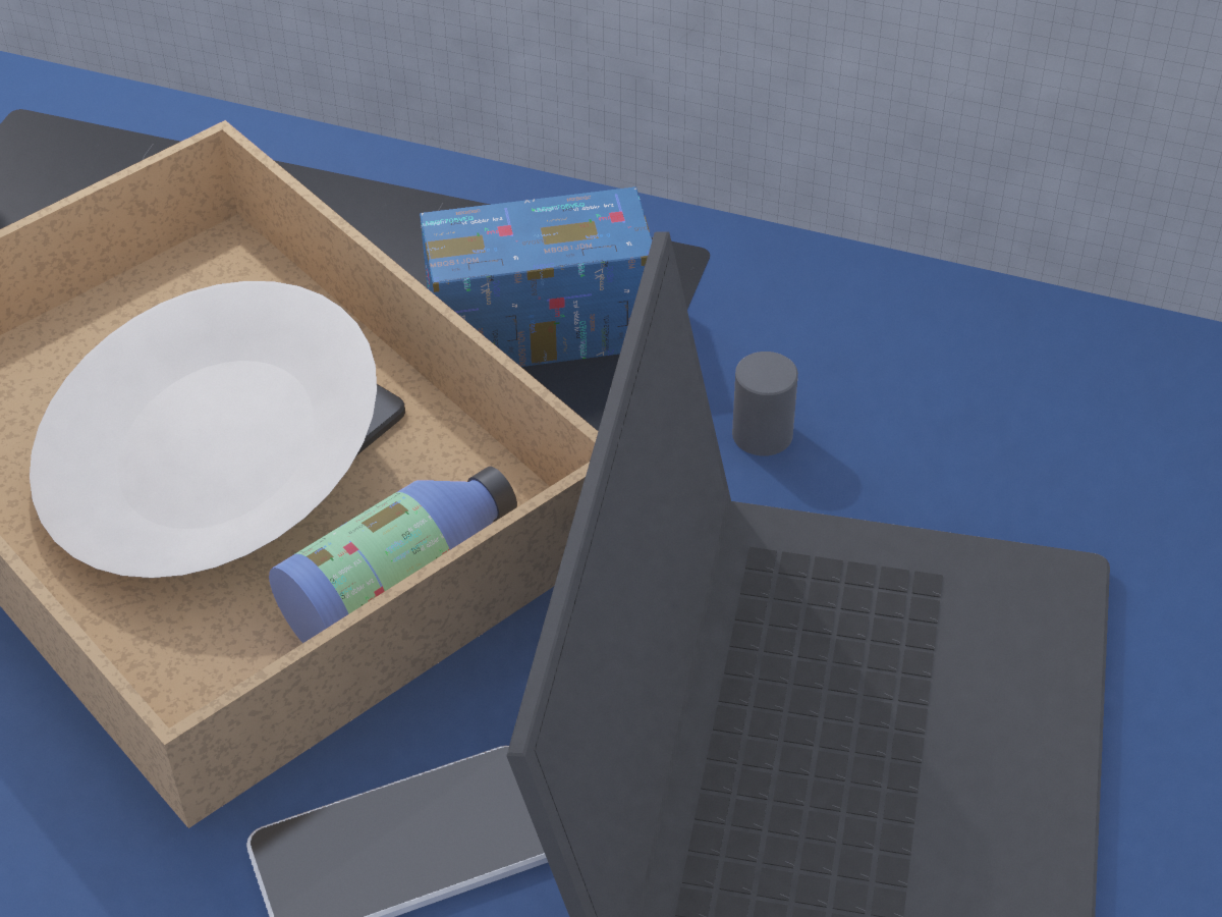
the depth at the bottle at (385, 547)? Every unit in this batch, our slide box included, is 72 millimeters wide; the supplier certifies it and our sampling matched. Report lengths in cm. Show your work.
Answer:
True size ≈ 4.4 cm
Endpoints: (370, 509), (412, 574)
Size in the image = √((412 − 370)² + (574 − 509)²) = 77 px
Focal length ≈ 2030 px
Distance = focal length × true size ÷ size in the image = 2030 × 4.4 ÷ 77 = 116.0 cm
